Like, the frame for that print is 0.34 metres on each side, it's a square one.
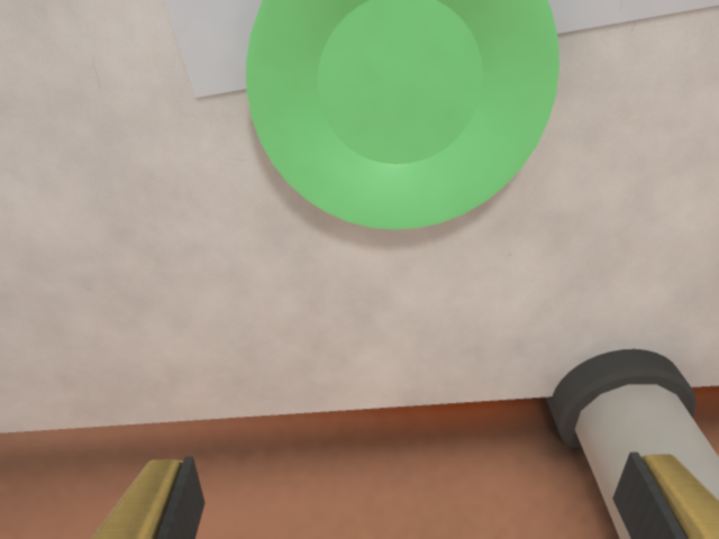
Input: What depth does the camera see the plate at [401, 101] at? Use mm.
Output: 260
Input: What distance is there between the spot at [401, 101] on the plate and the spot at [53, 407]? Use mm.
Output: 328
